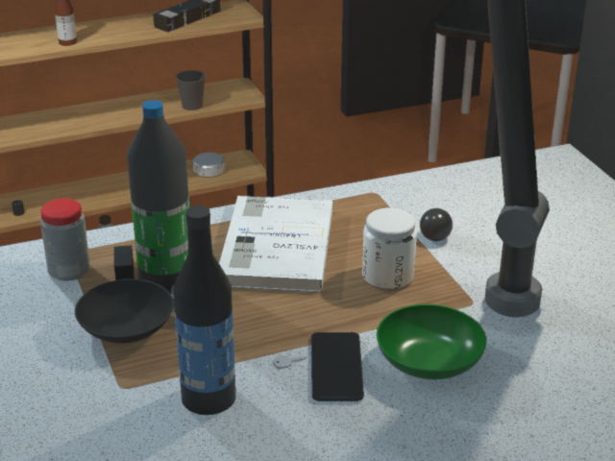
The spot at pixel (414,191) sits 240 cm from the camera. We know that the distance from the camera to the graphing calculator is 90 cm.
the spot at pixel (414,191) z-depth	240 cm
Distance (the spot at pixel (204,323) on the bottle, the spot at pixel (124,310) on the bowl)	37 cm
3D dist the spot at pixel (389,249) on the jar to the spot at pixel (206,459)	55 cm
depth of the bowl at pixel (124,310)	202 cm
